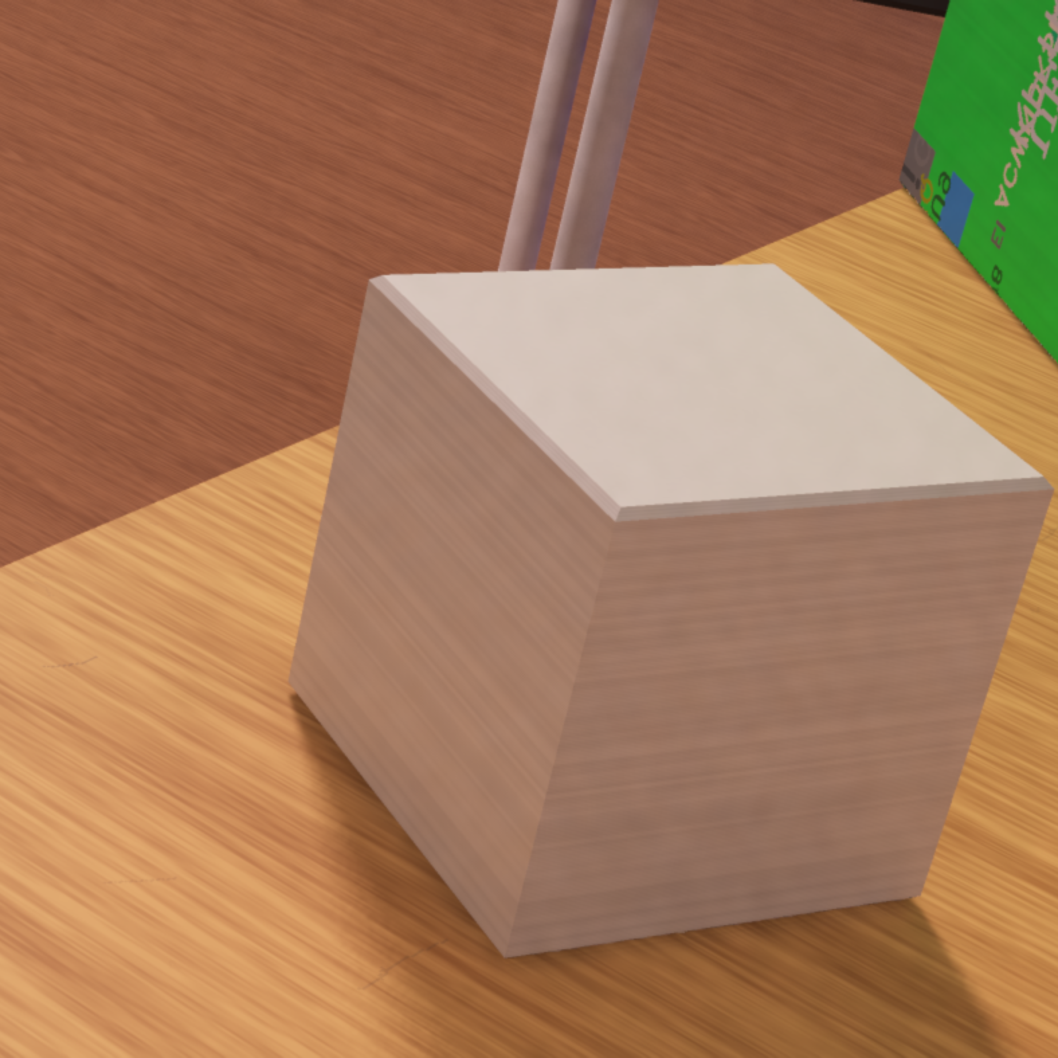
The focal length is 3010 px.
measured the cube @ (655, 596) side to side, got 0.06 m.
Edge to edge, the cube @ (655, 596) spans 0.06 m.
